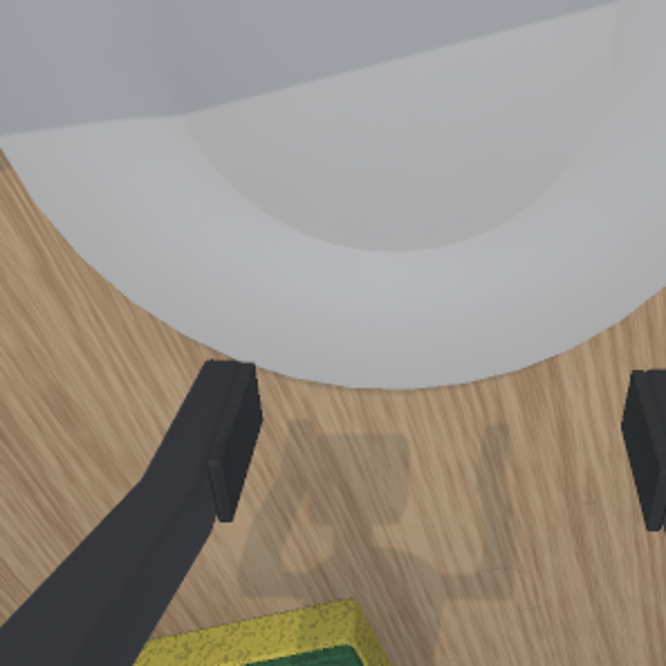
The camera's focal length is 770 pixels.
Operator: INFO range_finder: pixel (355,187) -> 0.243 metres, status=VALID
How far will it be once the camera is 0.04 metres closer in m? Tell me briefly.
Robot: That would be 0.203 metres.
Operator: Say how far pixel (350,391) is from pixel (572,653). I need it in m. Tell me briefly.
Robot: Straight line: 0.196 metres.
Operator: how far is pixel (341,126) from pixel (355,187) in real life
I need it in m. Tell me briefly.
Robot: Straight line: 0.02 metres.
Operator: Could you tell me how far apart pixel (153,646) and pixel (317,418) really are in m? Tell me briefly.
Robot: 0.159 metres
